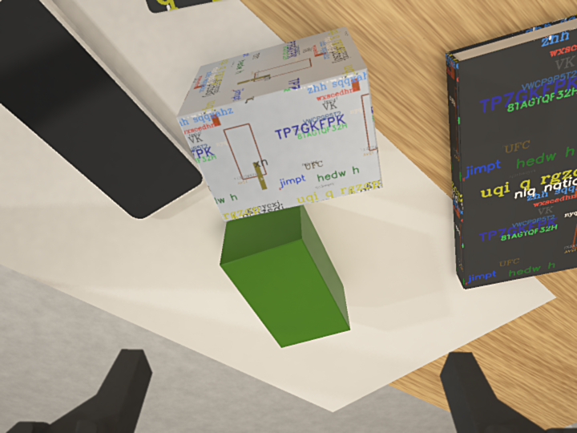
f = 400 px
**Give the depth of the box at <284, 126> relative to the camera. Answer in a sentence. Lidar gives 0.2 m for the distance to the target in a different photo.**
It's roughly 0.19 m from the lens.

